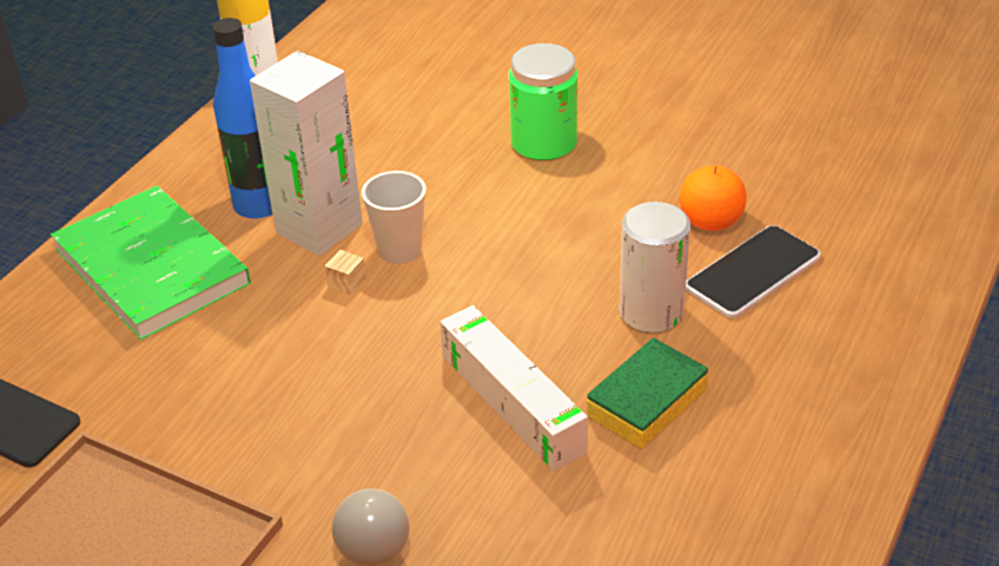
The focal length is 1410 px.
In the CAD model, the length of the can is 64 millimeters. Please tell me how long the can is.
64 millimeters
